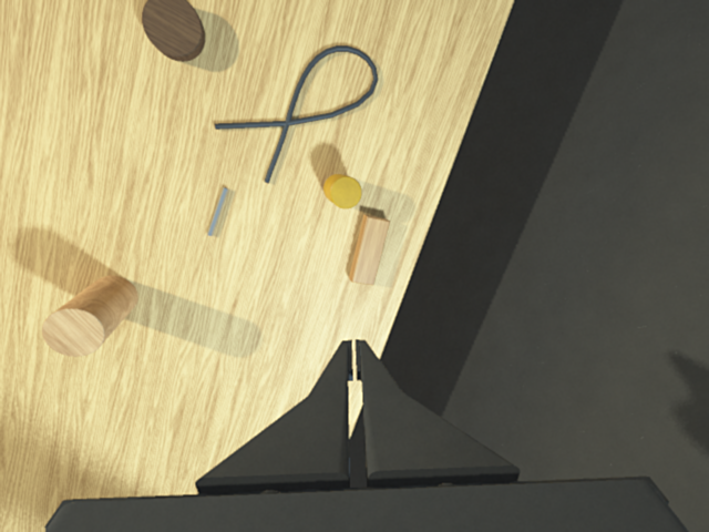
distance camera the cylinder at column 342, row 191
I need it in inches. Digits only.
14.5
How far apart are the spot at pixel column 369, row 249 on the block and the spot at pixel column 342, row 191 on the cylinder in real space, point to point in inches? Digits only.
3.5
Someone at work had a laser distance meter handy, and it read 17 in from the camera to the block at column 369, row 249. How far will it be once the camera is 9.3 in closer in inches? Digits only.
7.7
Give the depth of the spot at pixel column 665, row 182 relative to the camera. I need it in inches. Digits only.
17.7
